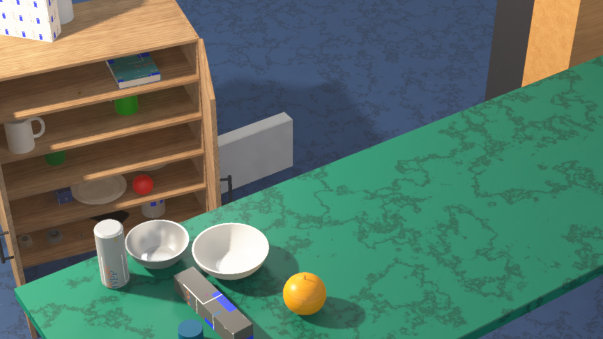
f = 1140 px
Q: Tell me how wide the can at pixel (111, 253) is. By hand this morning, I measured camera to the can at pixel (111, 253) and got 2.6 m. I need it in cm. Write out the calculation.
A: Distance ≈ 260.0 cm, as given
Opposite edges: (98, 256), (125, 252)
Size in the image = √((125 - 98)² + (256 - 252)²) = 27 px
Real size = distance × size in the image / focal length = 260.0 × 27 / 1140 = 6.2 cm
